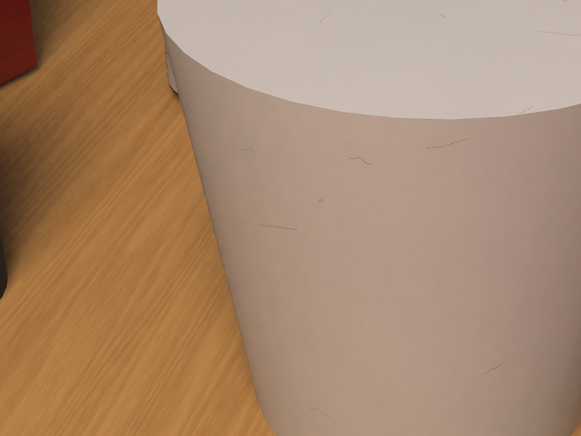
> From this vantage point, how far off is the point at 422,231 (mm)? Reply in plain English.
The point at 422,231 is at a depth of 302mm.
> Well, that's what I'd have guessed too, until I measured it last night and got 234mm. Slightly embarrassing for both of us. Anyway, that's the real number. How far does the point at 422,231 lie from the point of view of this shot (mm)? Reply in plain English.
Seen from the camera, the point at 422,231 lies at a depth of 234mm.
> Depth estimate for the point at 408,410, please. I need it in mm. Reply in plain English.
Relative to the camera, the point at 408,410 sits at a depth of 261mm.
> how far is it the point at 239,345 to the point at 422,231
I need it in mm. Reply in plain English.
The straight-line distance between the point at 239,345 and the point at 422,231 is 89mm.
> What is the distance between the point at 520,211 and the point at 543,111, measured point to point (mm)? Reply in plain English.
A straight line from the point at 520,211 to the point at 543,111 would be 19mm long.
